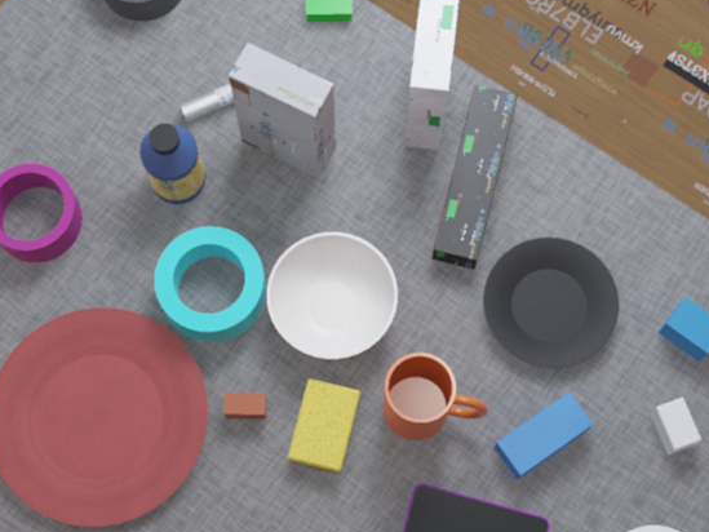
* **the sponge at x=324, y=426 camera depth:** 1.47 m
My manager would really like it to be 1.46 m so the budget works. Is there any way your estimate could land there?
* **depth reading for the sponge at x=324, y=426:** 1.47 m
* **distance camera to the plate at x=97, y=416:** 1.49 m
